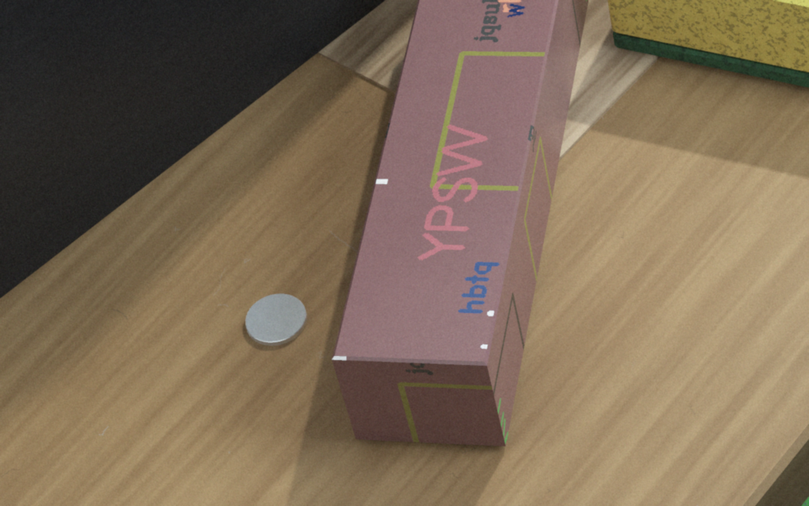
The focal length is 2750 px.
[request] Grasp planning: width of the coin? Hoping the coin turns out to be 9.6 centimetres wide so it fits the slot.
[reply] About 1.8 centimetres
